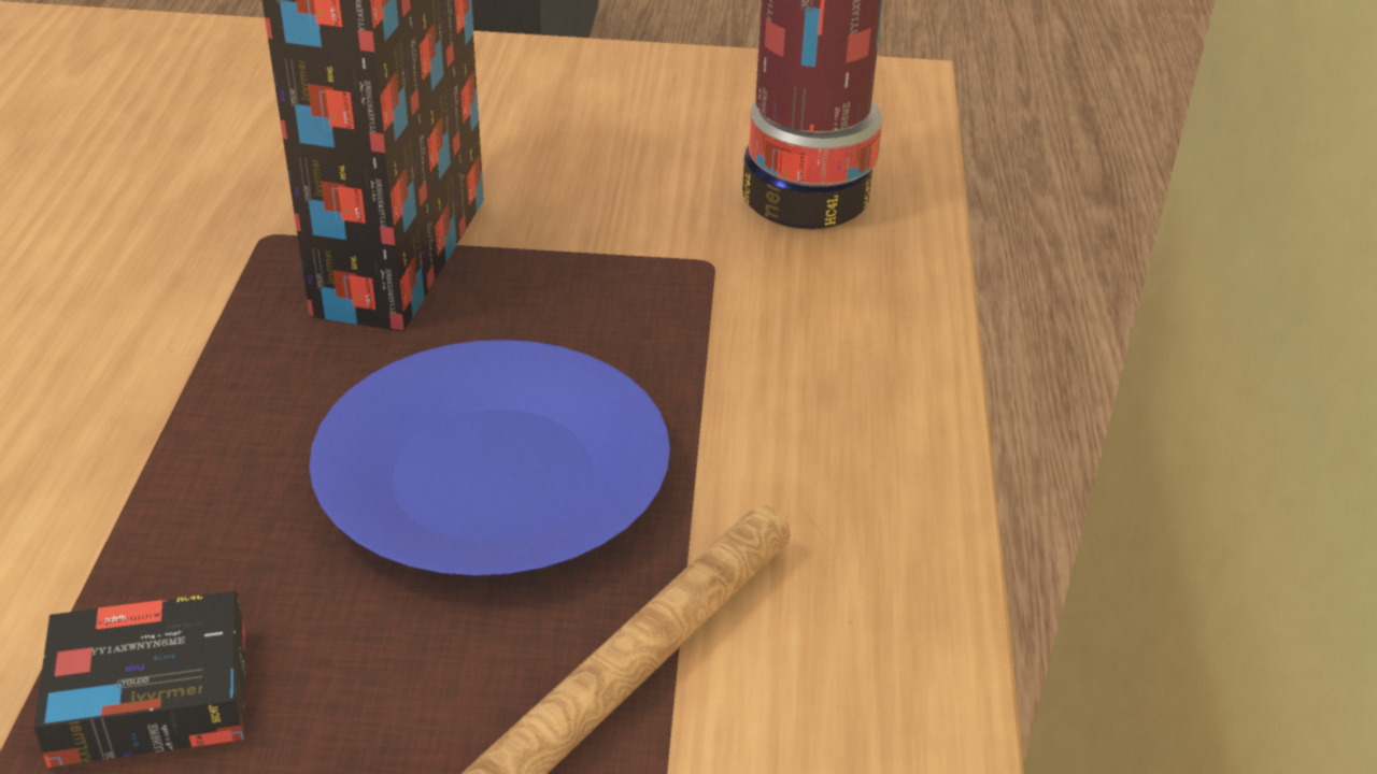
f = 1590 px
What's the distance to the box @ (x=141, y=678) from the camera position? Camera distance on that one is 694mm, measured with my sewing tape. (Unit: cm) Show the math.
Depth = 69.4 cm (your figure)
So the depth is 69.4 cm.
